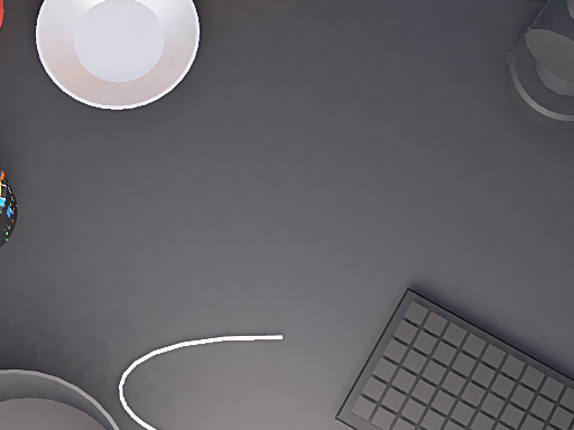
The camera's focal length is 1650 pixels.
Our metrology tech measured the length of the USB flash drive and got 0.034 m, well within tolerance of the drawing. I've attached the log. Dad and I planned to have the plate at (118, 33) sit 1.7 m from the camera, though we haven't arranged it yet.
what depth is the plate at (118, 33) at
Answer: 1.5 m
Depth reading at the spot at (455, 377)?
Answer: 1.42 m
